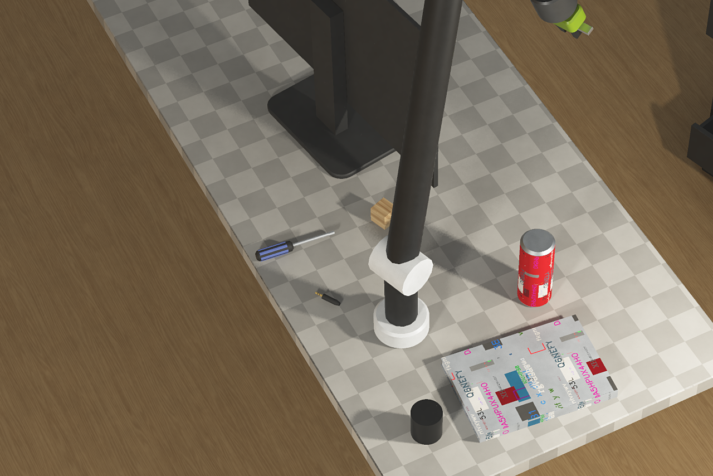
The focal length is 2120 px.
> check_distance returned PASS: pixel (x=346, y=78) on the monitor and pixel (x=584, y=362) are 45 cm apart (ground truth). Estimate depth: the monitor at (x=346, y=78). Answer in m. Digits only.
2.5
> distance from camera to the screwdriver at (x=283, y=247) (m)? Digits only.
2.44
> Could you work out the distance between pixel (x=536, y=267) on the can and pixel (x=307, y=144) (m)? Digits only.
0.36
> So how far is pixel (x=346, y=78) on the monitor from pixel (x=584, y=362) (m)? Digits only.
0.45
